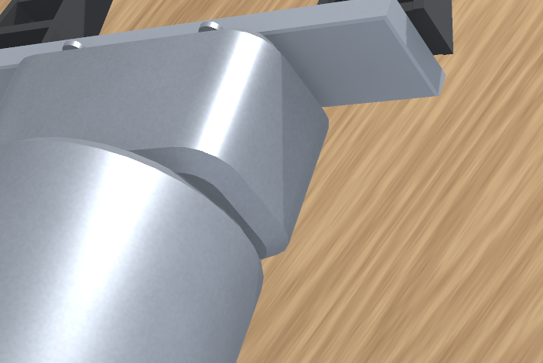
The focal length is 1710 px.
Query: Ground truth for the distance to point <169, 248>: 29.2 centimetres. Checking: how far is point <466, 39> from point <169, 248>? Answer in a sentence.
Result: The Euclidean distance from point <466, 39> to point <169, 248> measures 121.4 centimetres.
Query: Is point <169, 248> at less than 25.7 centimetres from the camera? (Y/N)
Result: N
